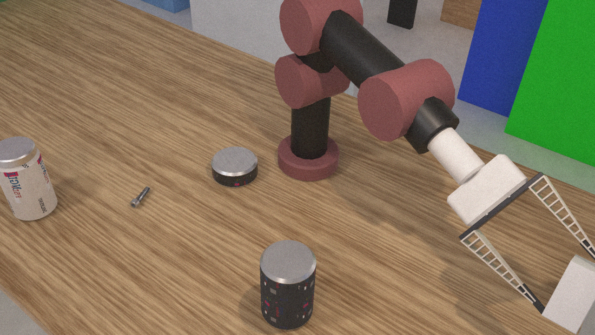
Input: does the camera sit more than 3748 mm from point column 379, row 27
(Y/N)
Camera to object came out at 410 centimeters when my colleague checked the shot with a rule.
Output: Y.
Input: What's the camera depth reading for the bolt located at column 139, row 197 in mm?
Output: 1164 mm.
